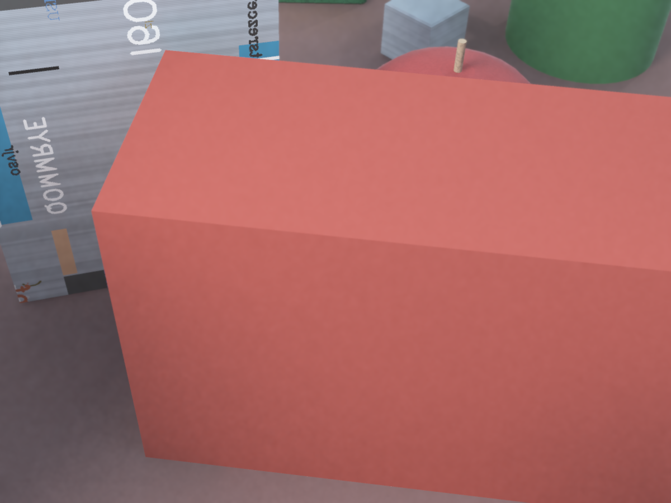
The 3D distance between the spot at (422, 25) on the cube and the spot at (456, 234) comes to 0.21 m.
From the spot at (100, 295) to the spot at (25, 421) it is 0.05 m.
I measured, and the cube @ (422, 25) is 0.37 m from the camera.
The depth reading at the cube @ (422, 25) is 0.37 m.
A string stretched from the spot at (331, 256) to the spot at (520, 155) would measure 0.05 m.
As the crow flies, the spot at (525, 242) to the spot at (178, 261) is 0.07 m.
